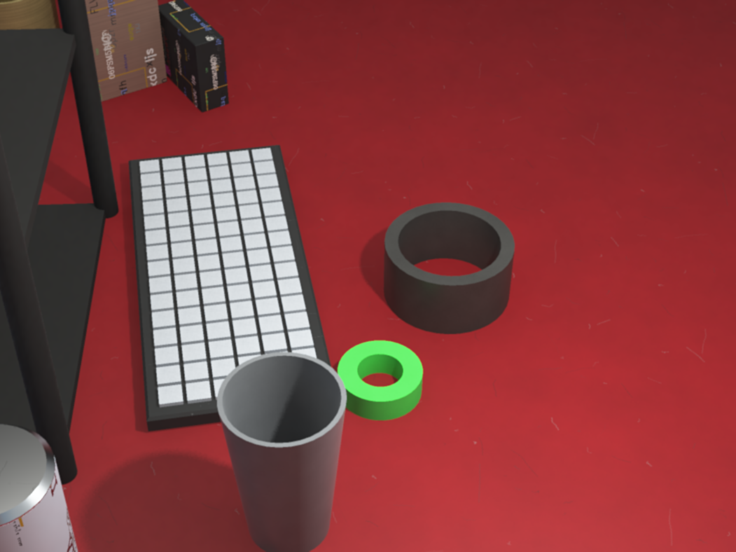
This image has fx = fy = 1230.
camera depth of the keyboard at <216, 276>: 922 millimeters.
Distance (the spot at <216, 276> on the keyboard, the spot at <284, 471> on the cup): 269 millimeters.
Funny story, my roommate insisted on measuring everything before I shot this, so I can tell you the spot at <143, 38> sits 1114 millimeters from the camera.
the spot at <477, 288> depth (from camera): 876 millimeters.
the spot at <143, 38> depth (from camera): 1114 millimeters.
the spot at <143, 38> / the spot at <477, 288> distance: 433 millimeters.
